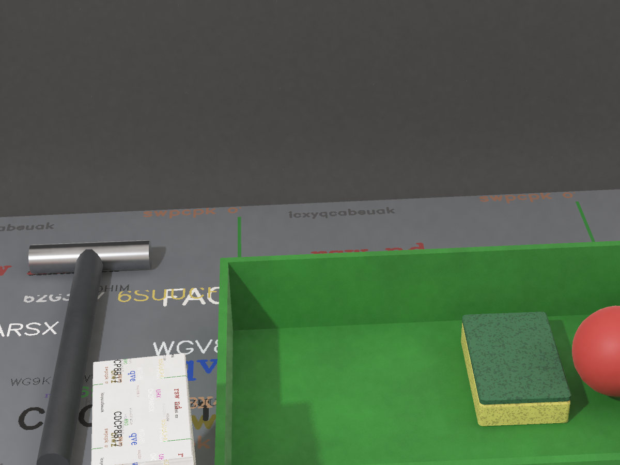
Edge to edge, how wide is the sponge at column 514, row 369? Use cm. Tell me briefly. Approximately 7.5 cm.
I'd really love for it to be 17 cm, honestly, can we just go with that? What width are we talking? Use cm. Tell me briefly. Looks like 7.5 cm.
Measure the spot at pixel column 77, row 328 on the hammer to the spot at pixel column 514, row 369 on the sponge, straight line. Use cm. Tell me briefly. Estimated: 36.5 cm.
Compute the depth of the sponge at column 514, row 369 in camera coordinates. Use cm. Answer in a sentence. The sponge at column 514, row 369 sits about 101.9 cm away.
